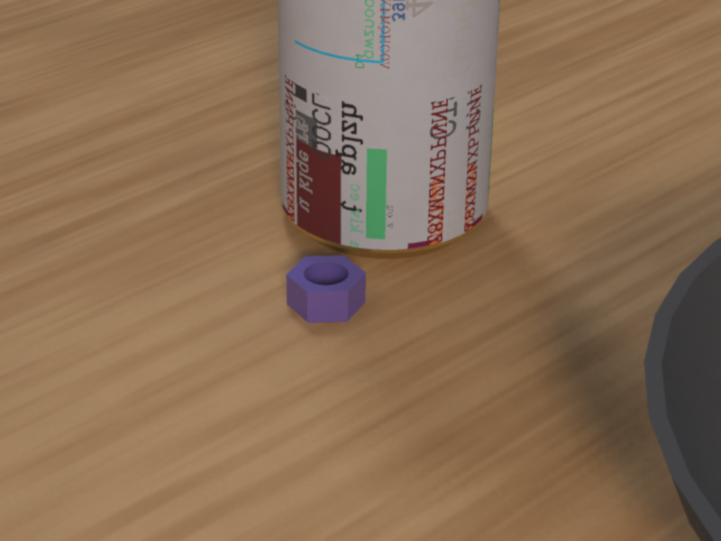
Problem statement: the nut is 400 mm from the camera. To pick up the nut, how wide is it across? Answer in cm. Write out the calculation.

Depth ≈ 40.0 cm (your figure)
Endpoints: (287, 288), (365, 288)
Apparent span = 365 − 287 = 78 px
Focal length ≈ 1600 px
Physical span = depth × apparent span ÷ focal length = 40.0 × 78 ÷ 1600 = 1.9 cm
